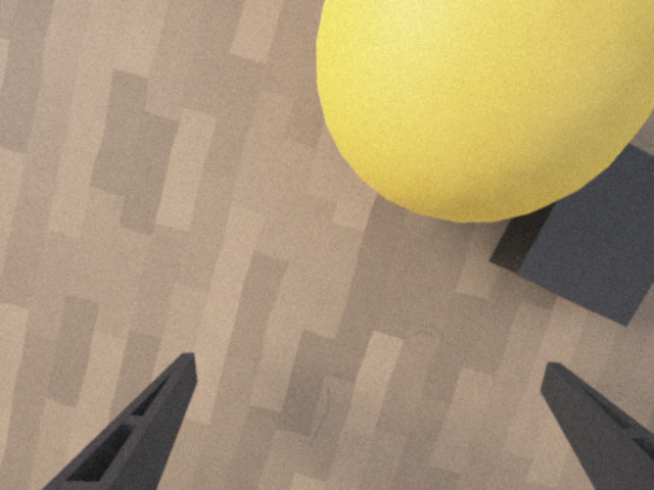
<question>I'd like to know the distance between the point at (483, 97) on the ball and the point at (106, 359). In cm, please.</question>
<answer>11 cm</answer>
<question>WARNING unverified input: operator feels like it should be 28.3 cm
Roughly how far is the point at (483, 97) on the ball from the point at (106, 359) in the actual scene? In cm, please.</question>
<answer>11 cm</answer>
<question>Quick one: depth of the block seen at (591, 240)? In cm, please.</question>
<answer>9.1 cm</answer>
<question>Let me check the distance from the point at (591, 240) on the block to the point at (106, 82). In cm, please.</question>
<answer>11.9 cm</answer>
